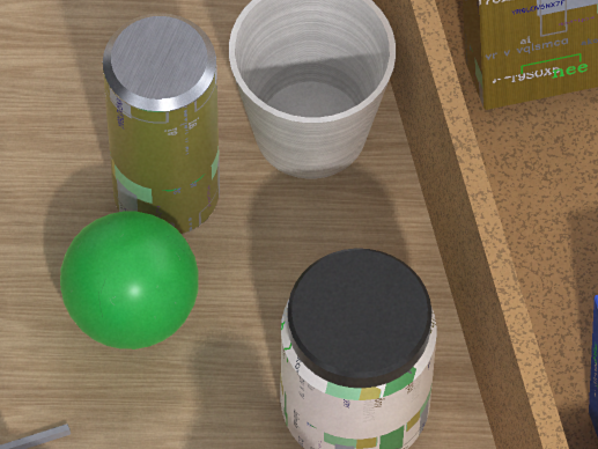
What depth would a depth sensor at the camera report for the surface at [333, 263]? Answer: 166 cm
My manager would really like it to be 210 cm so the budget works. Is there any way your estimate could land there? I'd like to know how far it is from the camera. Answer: 166 cm
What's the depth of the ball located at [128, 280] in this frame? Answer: 170 cm
